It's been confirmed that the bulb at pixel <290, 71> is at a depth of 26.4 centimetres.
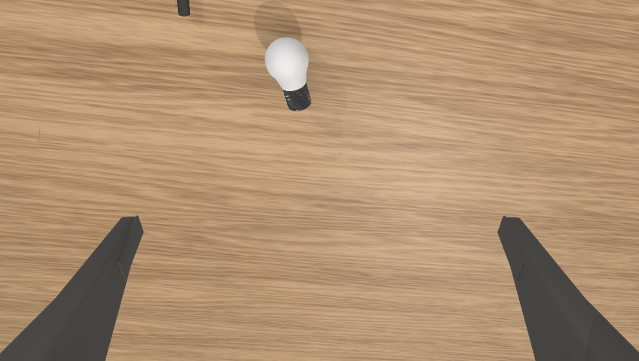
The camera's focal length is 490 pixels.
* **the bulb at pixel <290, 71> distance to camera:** 26.4 centimetres
